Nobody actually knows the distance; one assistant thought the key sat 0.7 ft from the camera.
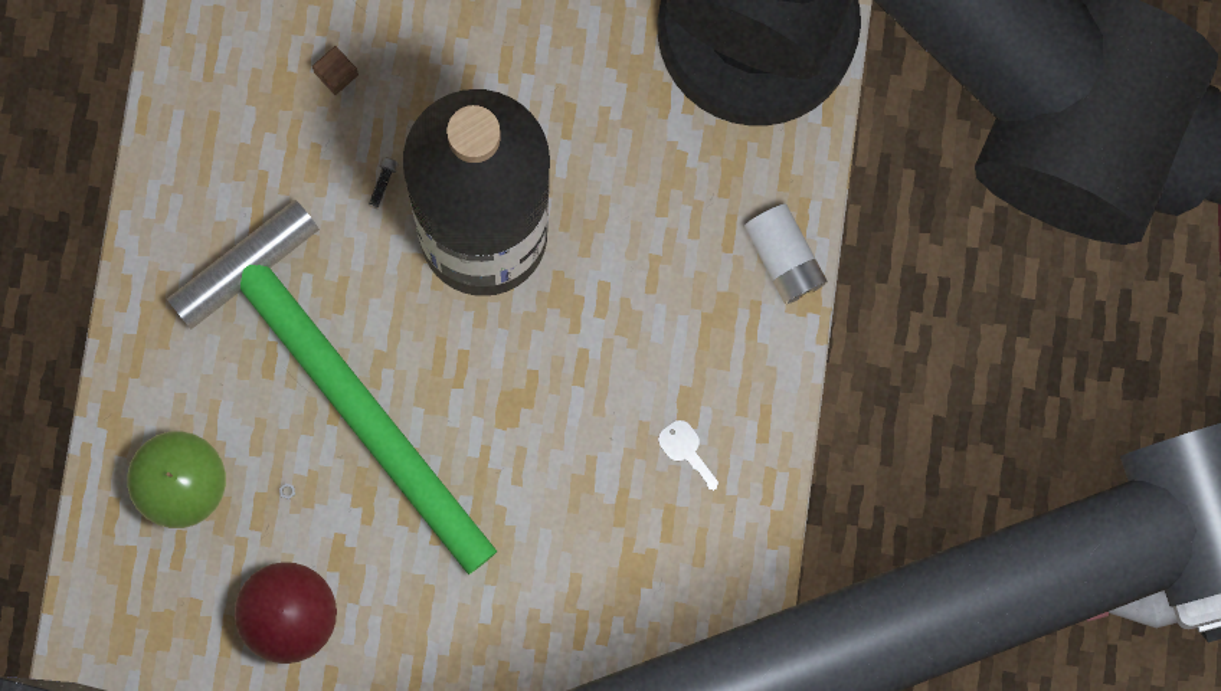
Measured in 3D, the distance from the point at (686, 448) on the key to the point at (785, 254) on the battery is 0.5 ft.
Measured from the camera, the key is 5.8 ft away.
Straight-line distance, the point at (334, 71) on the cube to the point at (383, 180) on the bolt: 0.3 ft.
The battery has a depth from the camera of 5.8 ft.
